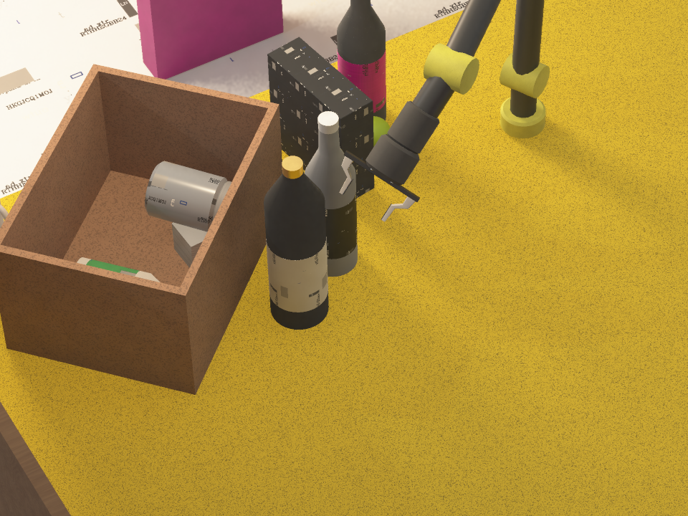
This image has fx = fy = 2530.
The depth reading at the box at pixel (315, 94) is 3.8 m.
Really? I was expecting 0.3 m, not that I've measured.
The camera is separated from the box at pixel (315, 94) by 3.8 m.
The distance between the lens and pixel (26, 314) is 3.7 m.
